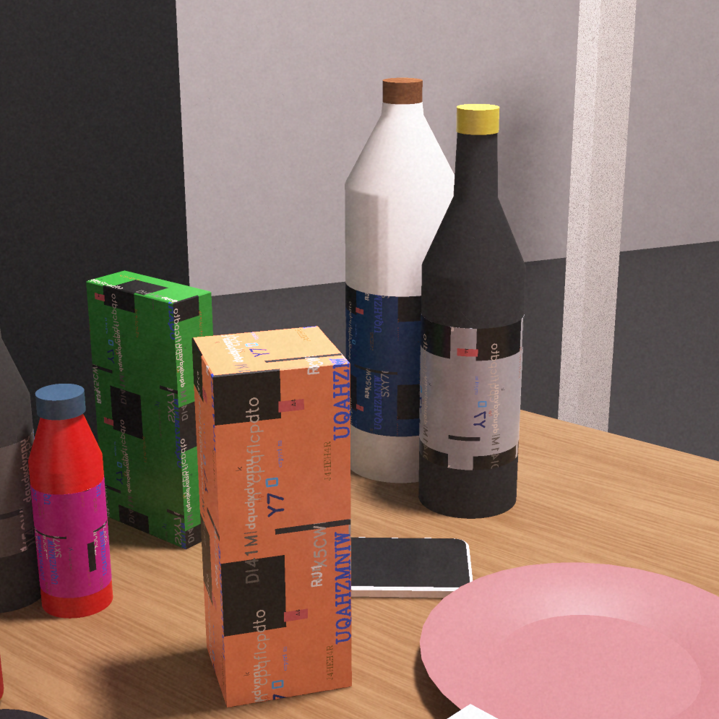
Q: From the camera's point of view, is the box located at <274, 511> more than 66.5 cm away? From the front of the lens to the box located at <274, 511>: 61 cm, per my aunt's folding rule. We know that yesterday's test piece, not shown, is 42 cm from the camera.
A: No
